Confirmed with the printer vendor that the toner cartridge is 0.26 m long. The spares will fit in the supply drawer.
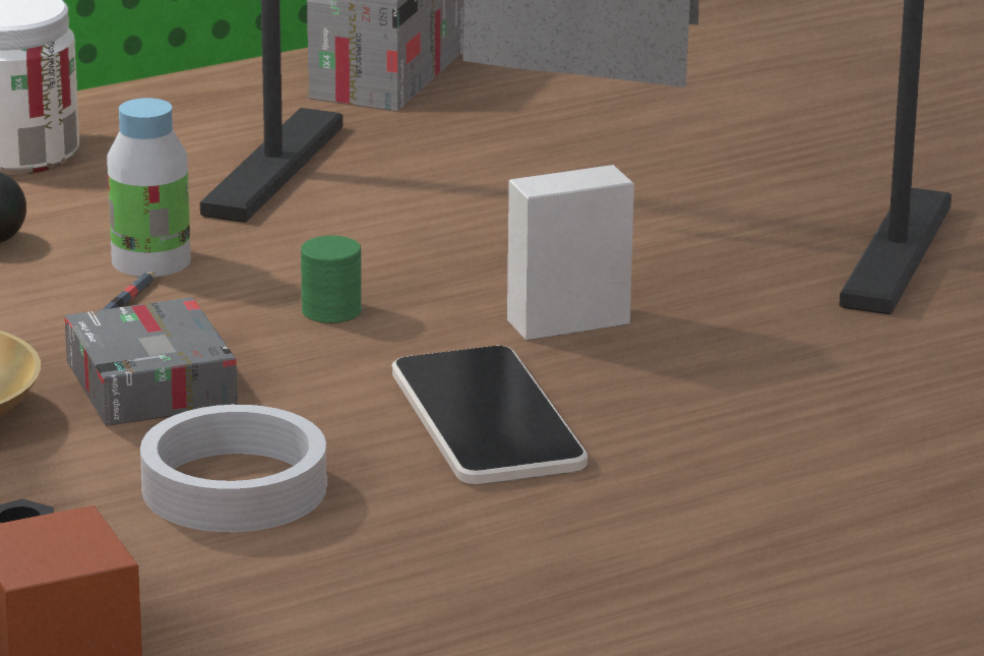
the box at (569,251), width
Close to 0.07 m.
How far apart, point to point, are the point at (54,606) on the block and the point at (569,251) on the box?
It's about 0.46 m.
